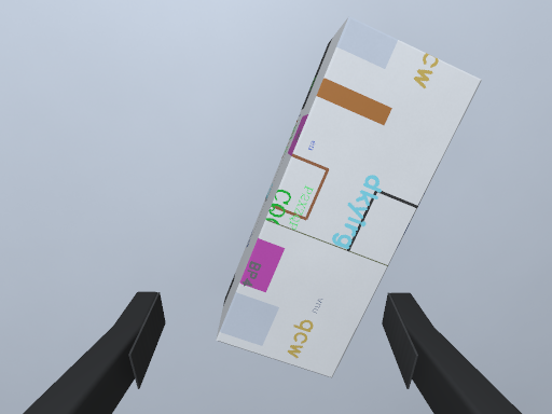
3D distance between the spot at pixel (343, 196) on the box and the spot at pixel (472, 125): 0.09 m
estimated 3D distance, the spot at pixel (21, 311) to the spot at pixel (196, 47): 0.16 m
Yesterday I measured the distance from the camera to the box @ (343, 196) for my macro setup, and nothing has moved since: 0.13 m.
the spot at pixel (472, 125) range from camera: 0.17 m
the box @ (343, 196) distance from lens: 0.13 m
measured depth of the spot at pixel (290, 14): 0.15 m
